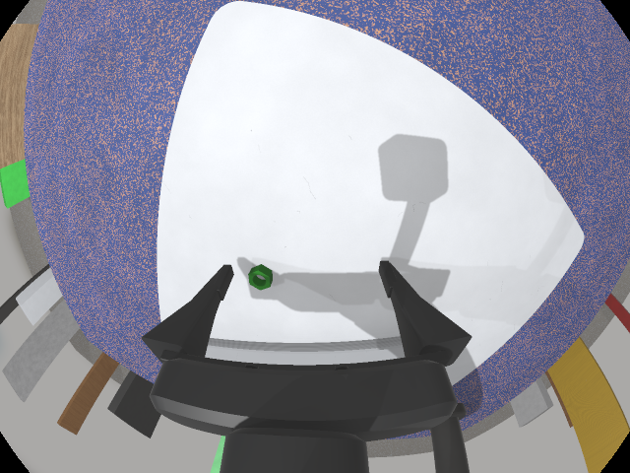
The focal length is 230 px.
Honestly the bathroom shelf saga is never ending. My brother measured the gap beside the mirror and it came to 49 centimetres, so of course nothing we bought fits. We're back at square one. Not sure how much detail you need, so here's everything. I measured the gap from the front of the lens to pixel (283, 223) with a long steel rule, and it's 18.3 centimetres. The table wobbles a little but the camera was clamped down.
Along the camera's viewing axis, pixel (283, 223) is 18.3 centimetres out.
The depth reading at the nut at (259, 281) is 20.7 centimetres.
